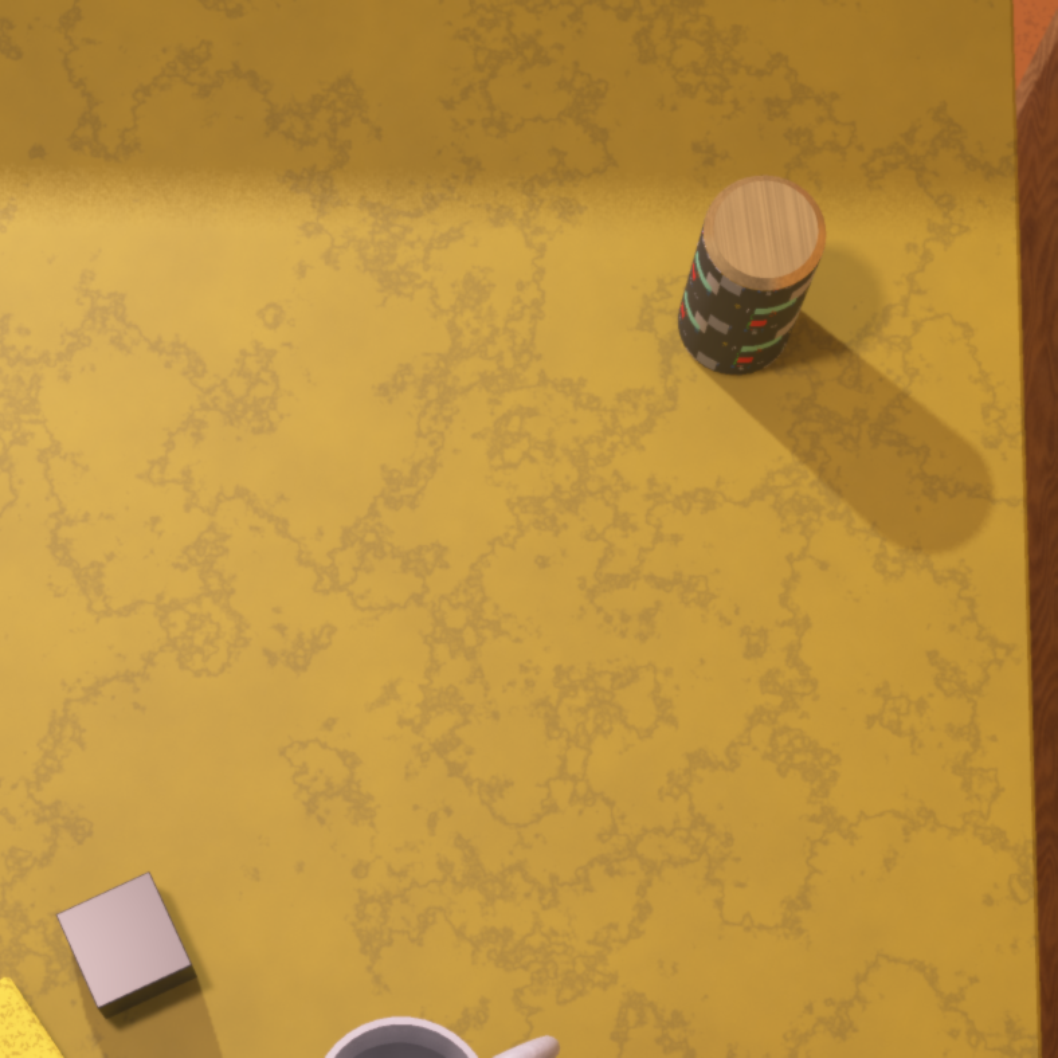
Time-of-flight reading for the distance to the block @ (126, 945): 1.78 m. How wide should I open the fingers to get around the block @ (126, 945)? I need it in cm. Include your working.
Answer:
Depth ≈ 178.0 cm (given)
Edge pixels: (80, 967), (172, 924)
Size in pixels = √((172 − 80)² + (967 − 924)²) = 102 px
Focal length ≈ 3260 px
Physical size = depth × size in pixels / focal length = 178.0 × 102 / 3260 = 5.6 cm
